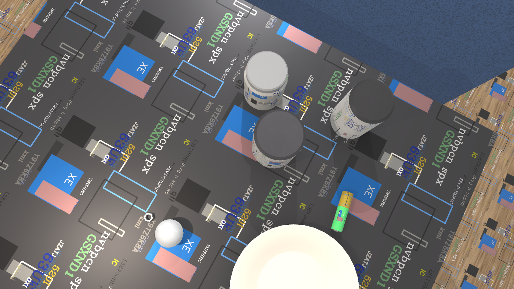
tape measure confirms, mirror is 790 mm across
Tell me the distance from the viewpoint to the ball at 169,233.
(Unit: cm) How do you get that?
Physical span ≈ 4.1 cm
Edge pixels: (155, 233), (183, 233)
Span in pixels = 183 − 155 = 28 px
Focal length ≈ 380 px
Depth = focal length × physical span / span in pixels = 380 × 4.1 / 28 = 55.6 cm
